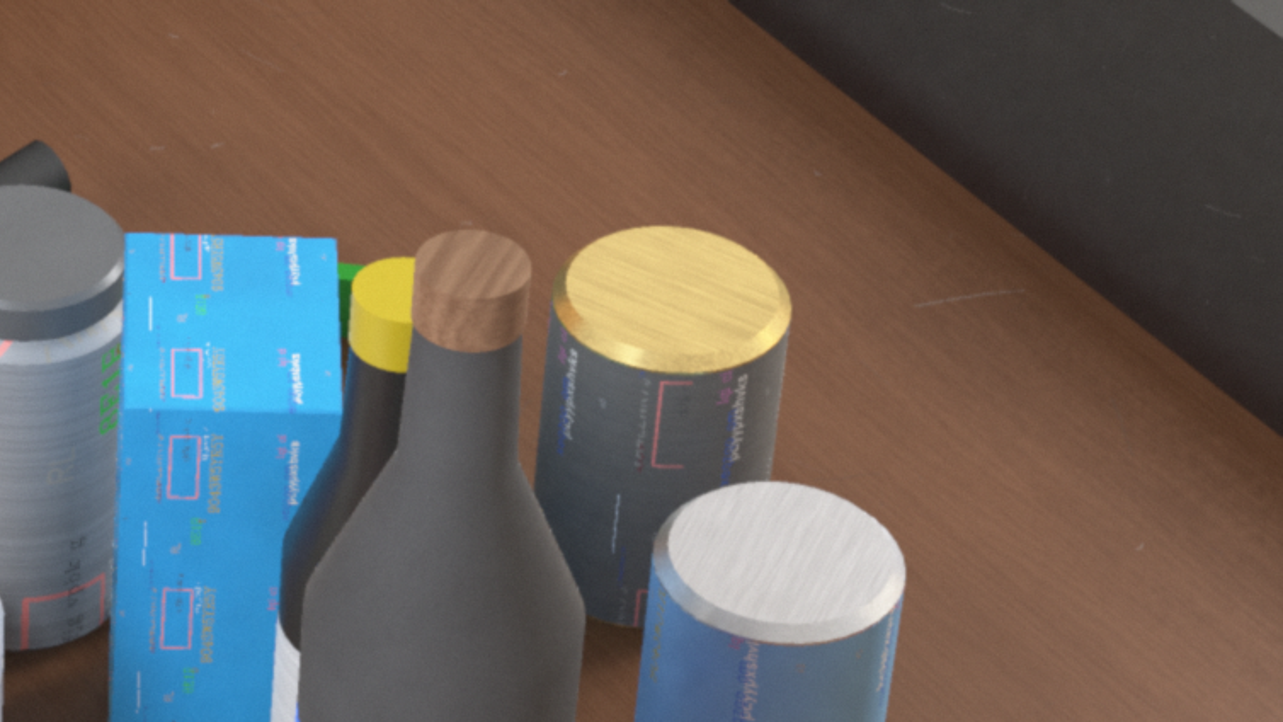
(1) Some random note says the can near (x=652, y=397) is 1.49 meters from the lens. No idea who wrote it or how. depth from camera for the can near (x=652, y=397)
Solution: 1.87 meters
